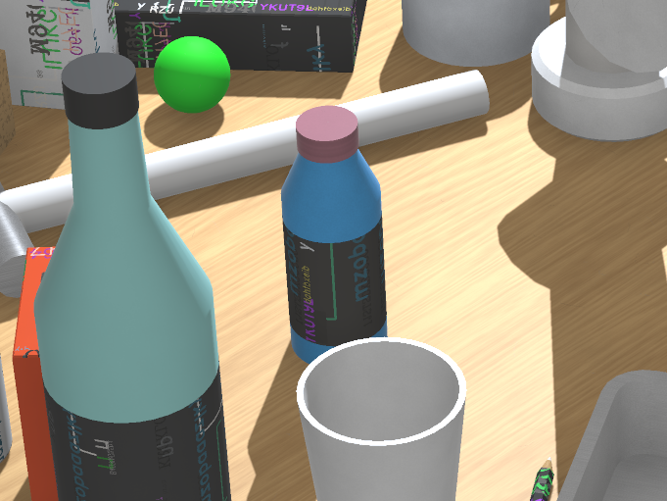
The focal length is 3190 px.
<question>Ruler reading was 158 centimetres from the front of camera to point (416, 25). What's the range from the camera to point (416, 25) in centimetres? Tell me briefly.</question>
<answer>The range from the camera to point (416, 25) is 158 centimetres.</answer>
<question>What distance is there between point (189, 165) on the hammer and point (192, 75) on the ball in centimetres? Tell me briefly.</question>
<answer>The distance from point (189, 165) on the hammer to point (192, 75) on the ball is 6 centimetres.</answer>
